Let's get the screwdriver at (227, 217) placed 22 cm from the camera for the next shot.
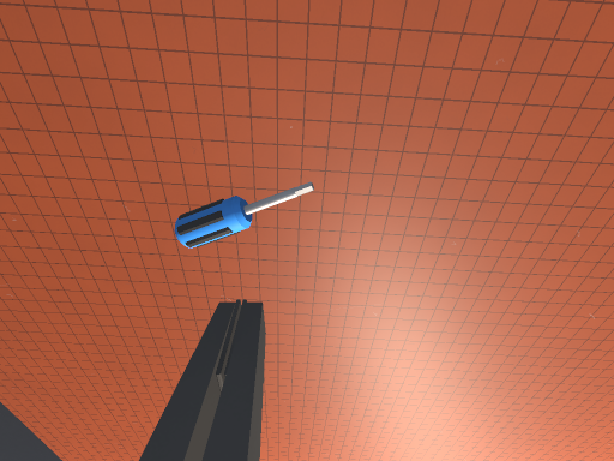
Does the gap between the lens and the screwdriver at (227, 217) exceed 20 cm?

No

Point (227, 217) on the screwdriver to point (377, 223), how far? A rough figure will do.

About 9 cm

